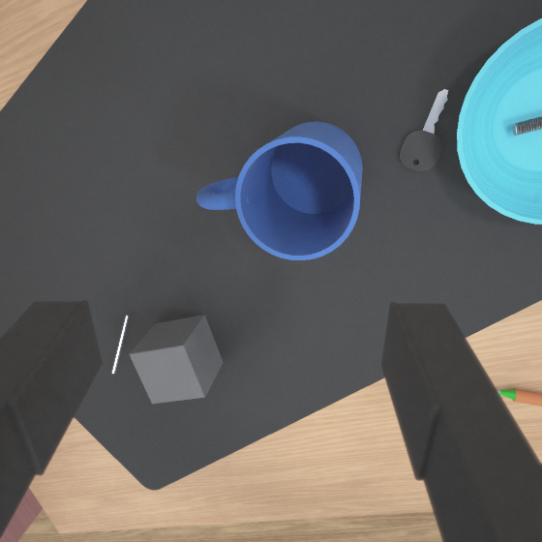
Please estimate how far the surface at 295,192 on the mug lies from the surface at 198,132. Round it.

roughly 3 inches

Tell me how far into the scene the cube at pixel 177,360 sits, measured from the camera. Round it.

roughly 14 inches

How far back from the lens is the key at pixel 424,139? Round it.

roughly 12 inches

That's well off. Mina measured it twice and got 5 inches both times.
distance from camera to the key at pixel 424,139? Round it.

5 inches

